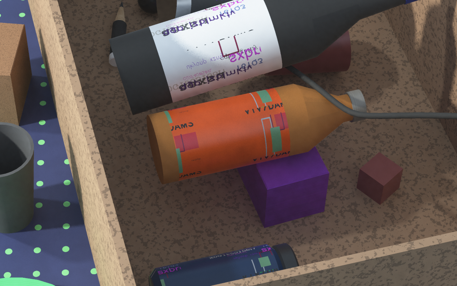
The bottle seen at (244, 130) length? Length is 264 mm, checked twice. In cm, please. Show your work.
Actual size ~ 26.4 cm (as stated)
So the length is 26.4 cm.
